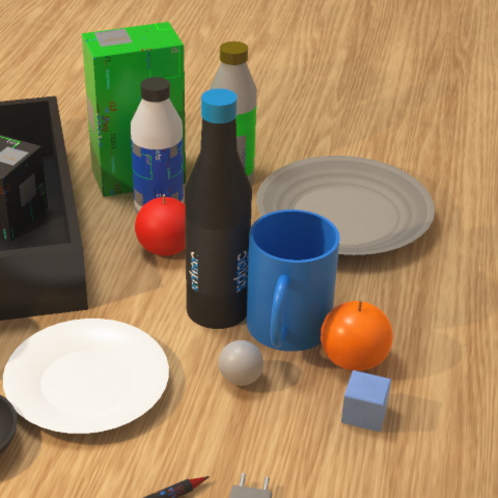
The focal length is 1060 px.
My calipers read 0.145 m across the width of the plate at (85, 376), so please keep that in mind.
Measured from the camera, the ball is 0.912 m away.
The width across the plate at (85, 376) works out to 0.145 m.
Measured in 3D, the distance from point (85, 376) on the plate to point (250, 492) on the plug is 0.202 m.
